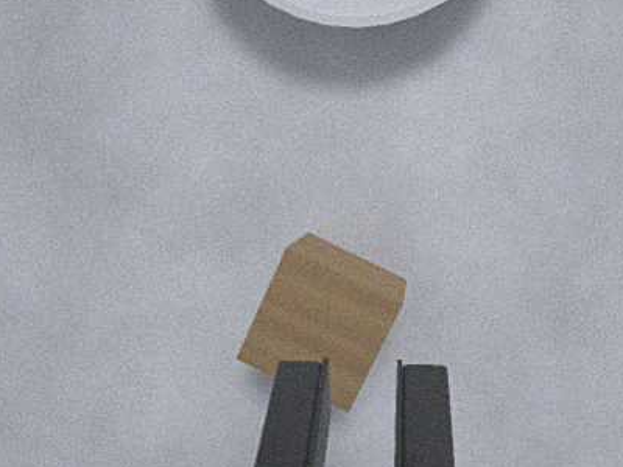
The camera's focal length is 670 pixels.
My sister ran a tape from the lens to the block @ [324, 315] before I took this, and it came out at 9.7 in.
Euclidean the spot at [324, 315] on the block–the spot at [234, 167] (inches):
3.3
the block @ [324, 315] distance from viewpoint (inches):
9.7
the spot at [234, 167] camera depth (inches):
11.6
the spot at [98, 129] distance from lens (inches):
11.9
